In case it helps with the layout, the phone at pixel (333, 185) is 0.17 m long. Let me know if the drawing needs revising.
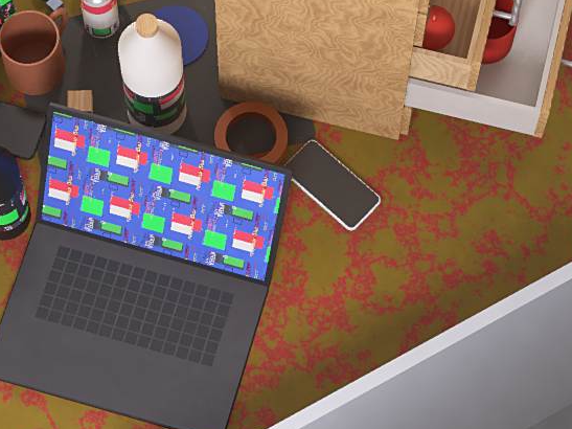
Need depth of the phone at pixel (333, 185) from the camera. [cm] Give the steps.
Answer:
True size = 17.0 cm, as given
Opposite edges: (296, 153), (367, 216)
Size in the image = sqrt((367 - 296)**2 + (216 - 153)**2) = 95 px
Focal length ~ 2210 px
Distance from the camera = focal length * true size / size in the image = 2210 * 17.0 / 95 = 395.5 cm
